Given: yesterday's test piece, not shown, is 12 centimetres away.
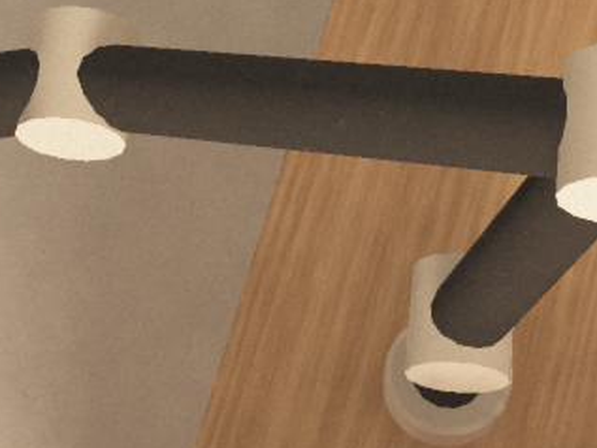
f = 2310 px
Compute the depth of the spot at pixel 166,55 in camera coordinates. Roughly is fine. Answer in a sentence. Seen from the camera, the spot at pixel 166,55 lies at a depth of 128 centimetres.
